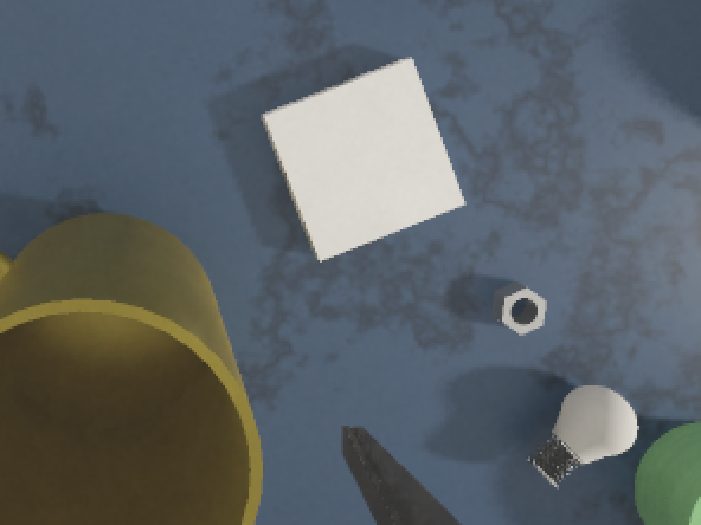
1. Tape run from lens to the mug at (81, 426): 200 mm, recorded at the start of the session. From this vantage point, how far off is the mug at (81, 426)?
200 mm
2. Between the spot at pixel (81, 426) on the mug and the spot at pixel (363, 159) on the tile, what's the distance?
109 mm
